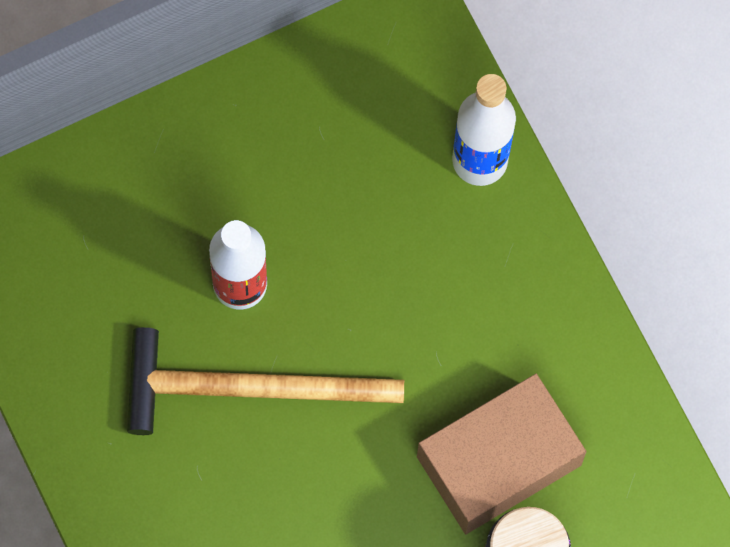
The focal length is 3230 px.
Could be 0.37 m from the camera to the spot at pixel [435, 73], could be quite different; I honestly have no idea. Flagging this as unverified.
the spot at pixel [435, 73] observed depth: 3.5 m
